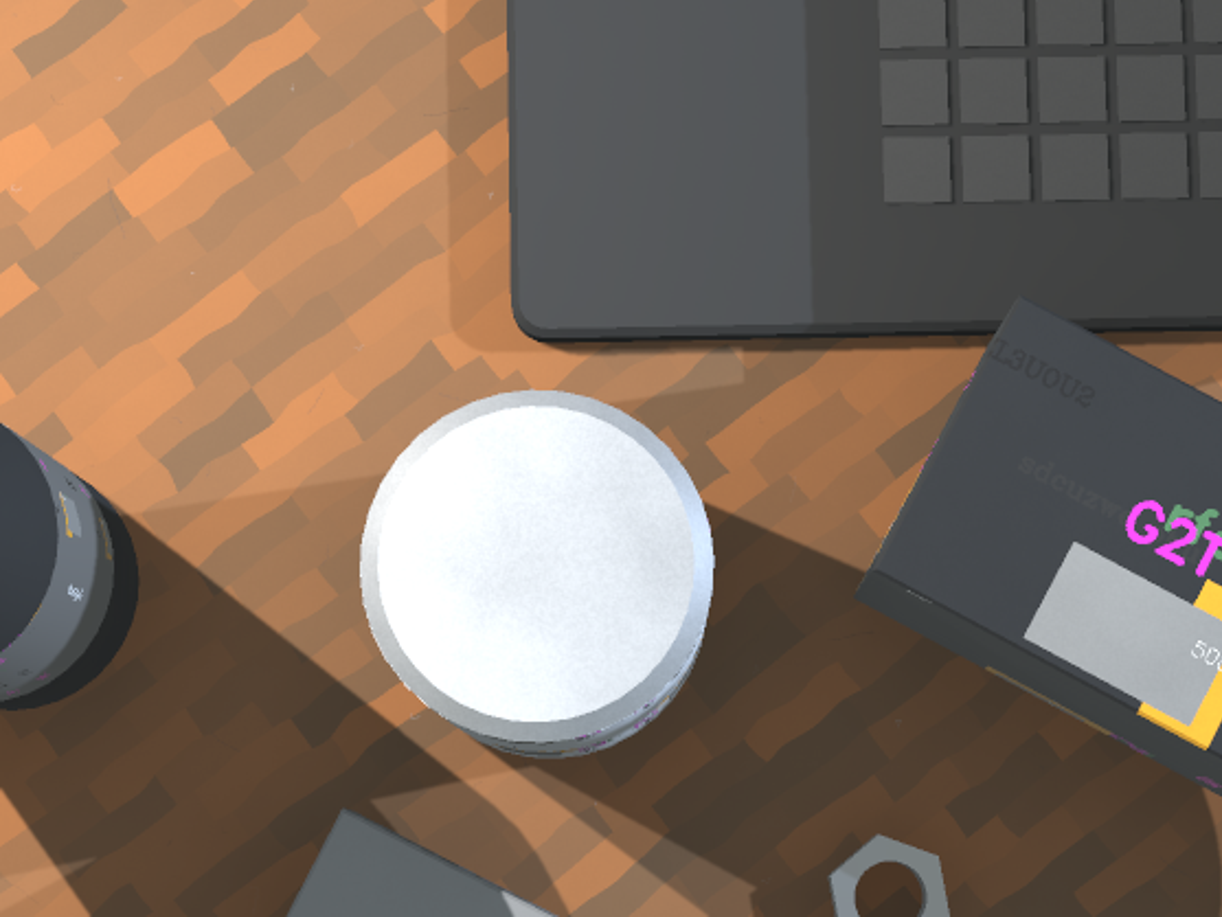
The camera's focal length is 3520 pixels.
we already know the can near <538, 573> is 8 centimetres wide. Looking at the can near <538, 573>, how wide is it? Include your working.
Physical size ≈ 8.0 cm, as given
No estimate is needed, so the answer is 8.0 cm.
